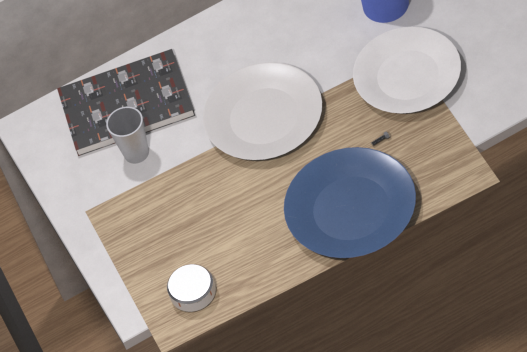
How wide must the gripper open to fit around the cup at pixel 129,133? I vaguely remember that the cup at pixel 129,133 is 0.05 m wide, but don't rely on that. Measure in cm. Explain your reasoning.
Depth ≈ 419.8 cm
Edges: (116, 143), (144, 126)
Span in pixels = √((144 - 116)² + (143 - 126)²) = 33 px
Focal length ≈ 2250 px
True span = depth × span in pixels / focal length = 419.8 × 33 / 2250 = 6.2 cm
